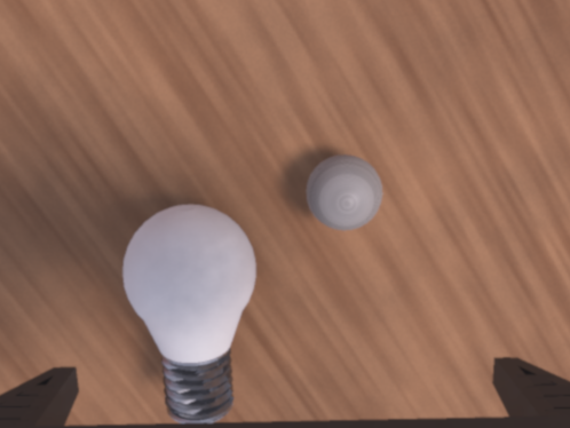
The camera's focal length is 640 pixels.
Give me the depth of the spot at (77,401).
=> About 271 millimetres
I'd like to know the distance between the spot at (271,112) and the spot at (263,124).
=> About 5 millimetres
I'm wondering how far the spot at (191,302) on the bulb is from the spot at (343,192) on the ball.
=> About 61 millimetres
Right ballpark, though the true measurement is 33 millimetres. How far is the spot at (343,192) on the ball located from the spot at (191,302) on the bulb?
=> 33 millimetres
